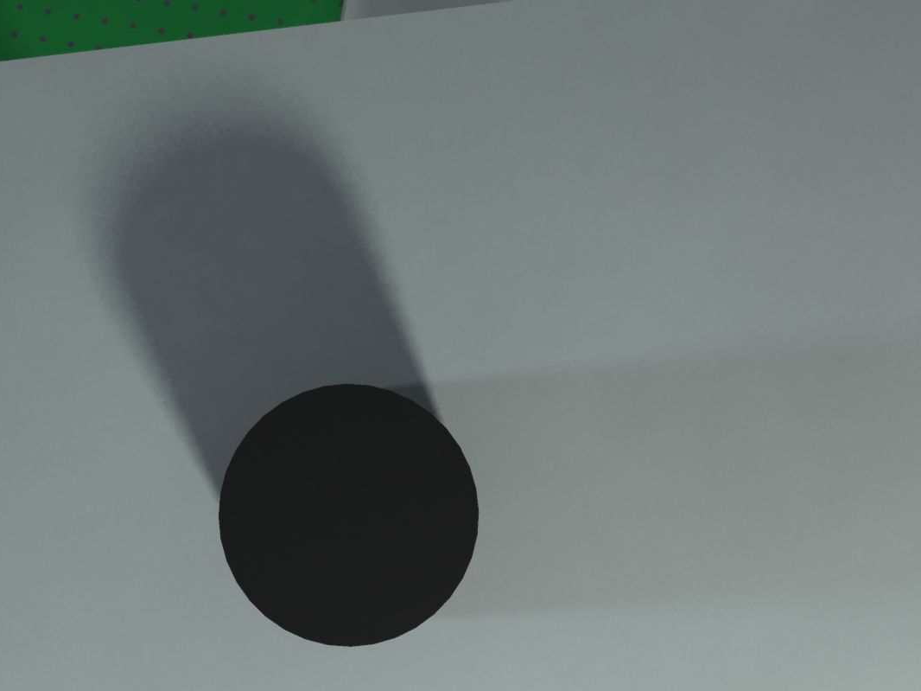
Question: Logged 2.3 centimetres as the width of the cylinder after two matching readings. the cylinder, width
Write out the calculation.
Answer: Real span = 2.3 cm (your figure)
No estimate is needed, so the answer is 2.3 cm.
